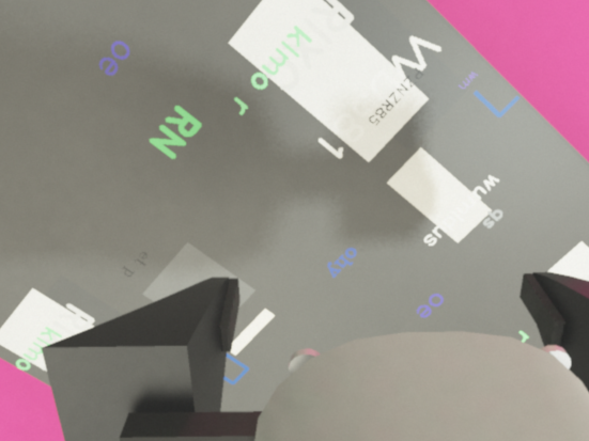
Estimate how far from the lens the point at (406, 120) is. about 15.4 centimetres
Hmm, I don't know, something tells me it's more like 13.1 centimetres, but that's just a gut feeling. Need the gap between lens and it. about 15.4 centimetres
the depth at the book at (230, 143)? about 15.4 centimetres
